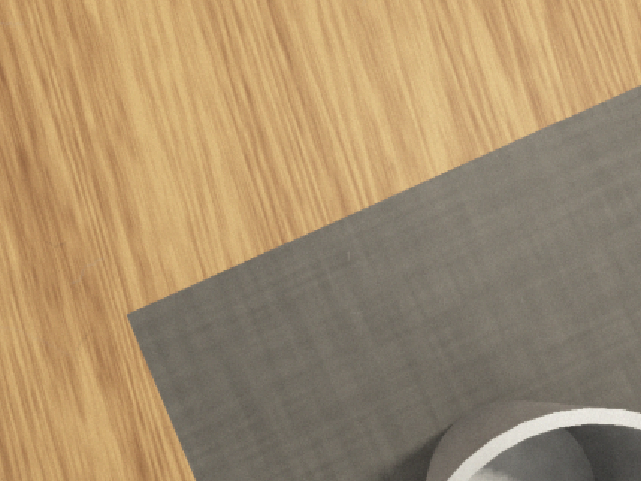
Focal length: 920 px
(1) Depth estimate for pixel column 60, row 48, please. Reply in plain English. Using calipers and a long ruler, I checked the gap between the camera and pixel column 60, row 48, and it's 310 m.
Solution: I think there's been a mix-up: it looks like 306 mm, not 310 m.
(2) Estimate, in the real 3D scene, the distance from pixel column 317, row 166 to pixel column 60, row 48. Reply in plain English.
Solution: Just about 93 mm.
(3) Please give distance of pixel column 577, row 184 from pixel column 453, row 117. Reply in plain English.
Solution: Estimated: 46 mm.
